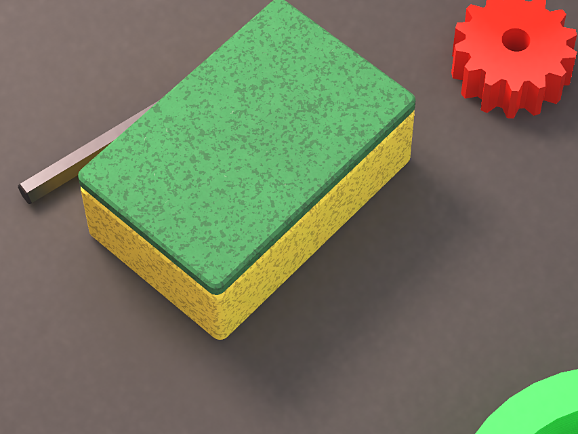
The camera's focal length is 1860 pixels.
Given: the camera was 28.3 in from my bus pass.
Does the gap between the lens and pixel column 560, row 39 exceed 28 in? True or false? False
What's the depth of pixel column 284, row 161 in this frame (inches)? Approximately 22.4 in
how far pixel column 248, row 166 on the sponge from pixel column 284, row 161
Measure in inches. Approximately 0.4 in
